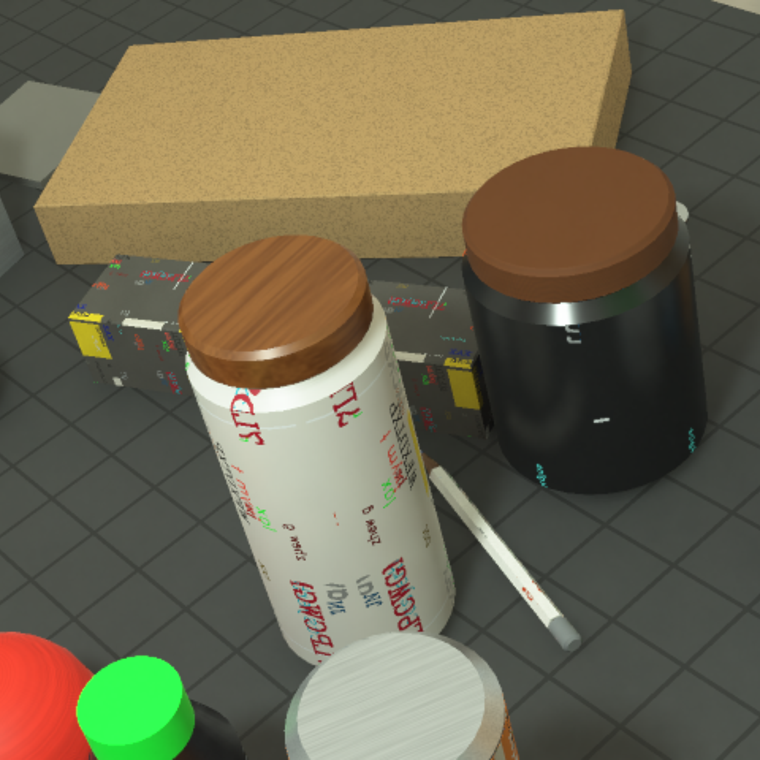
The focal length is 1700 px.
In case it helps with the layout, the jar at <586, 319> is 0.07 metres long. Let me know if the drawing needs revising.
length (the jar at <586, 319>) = 0.07 metres
